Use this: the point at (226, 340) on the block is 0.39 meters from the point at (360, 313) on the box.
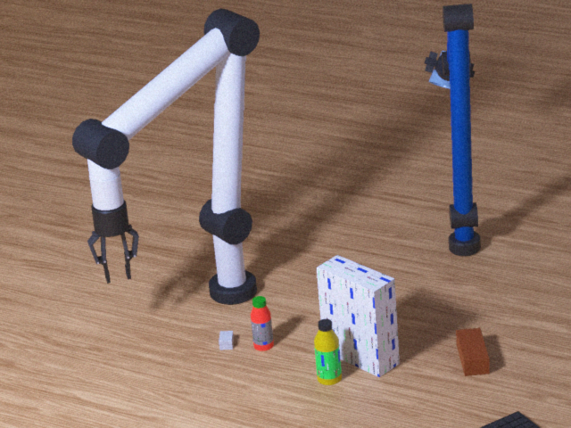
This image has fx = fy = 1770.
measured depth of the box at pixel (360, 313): 4.2 meters
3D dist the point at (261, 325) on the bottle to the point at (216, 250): 0.3 meters
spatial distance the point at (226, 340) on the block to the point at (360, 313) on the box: 0.39 meters
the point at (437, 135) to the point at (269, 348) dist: 1.22 meters
